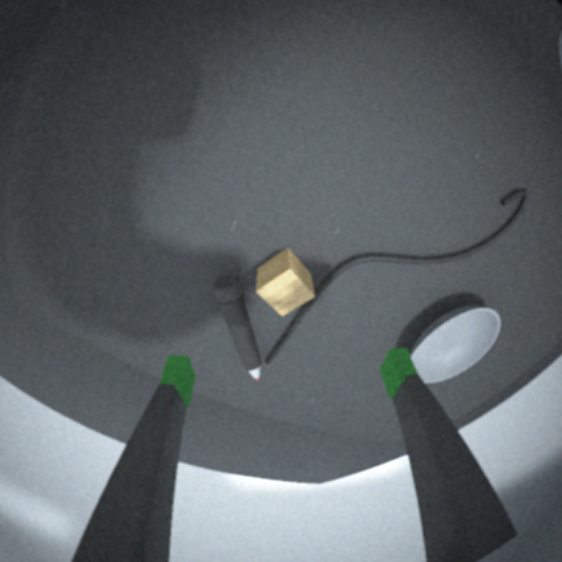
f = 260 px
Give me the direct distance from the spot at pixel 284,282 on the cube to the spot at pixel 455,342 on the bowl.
About 21.6 centimeters

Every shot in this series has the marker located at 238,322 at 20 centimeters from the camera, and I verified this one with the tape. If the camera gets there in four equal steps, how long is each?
5 centimeters

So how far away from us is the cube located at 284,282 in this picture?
About 16.8 centimeters

